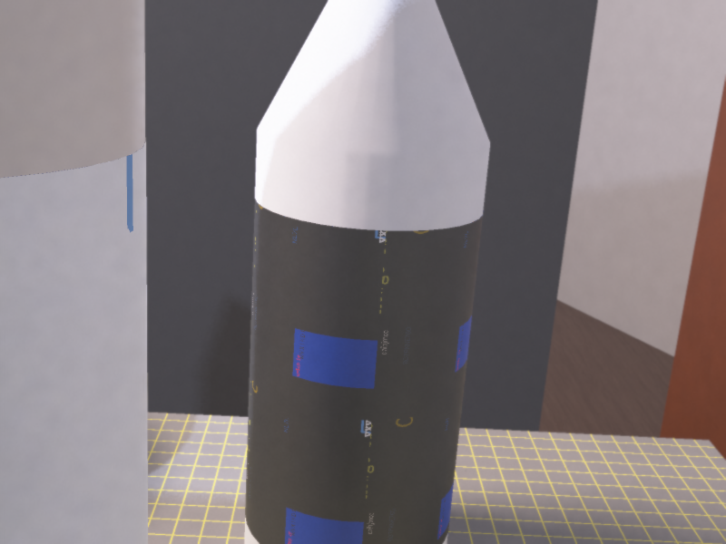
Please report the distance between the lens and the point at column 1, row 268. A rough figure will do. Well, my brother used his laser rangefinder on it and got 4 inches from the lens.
4 inches
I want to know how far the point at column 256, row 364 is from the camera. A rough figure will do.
~9 inches
